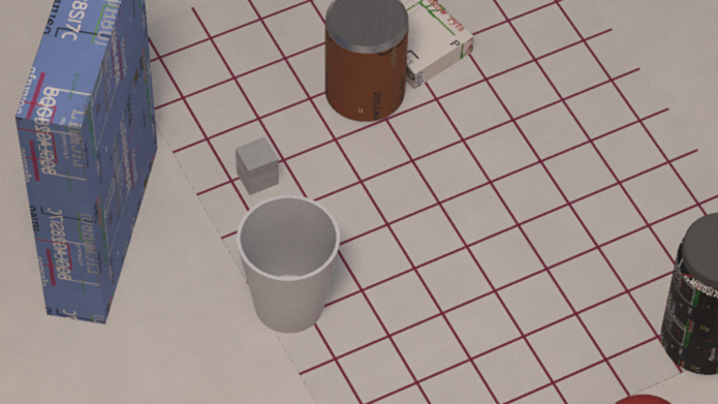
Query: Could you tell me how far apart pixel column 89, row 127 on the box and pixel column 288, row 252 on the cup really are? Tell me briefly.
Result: About 0.28 meters apart.
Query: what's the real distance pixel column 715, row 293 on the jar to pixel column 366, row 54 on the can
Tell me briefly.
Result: Looks like 0.39 meters.
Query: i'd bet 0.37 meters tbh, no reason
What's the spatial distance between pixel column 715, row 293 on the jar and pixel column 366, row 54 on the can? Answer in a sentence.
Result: My estimate is 0.39 meters.
